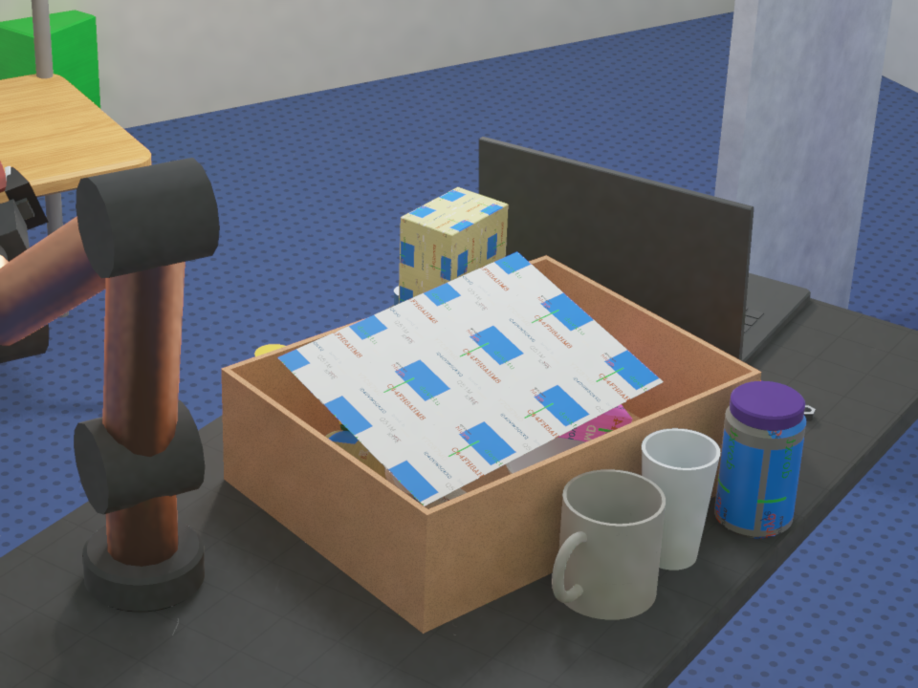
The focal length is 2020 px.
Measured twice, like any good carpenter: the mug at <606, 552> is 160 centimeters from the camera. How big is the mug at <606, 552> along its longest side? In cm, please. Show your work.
Depth ~ 160.0 cm (as stated)
Edges: (600, 618), (615, 470)
Apparent size = sqrt((615 - 600)**2 + (618 - 470)**2) = 149 px
Real size = depth * apparent size / focal length = 160.0 * 149 / 2020 = 11.8 cm
